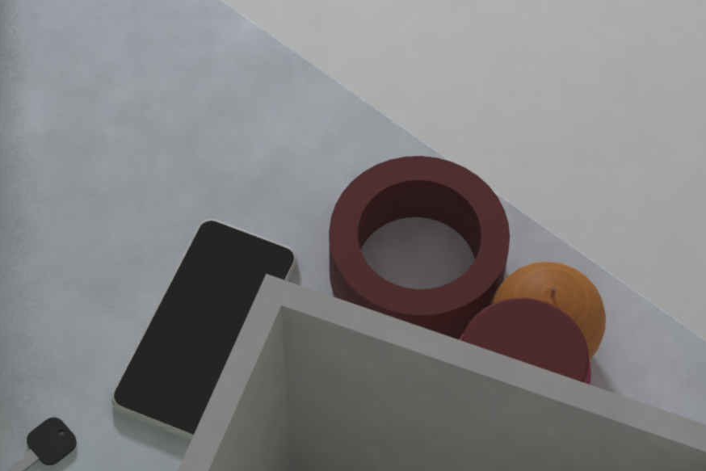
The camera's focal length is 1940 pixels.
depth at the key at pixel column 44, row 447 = 116.8 cm
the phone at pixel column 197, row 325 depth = 120.2 cm
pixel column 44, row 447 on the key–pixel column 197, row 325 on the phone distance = 11.9 cm
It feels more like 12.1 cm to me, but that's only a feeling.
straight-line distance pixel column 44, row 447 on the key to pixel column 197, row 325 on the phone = 11.9 cm
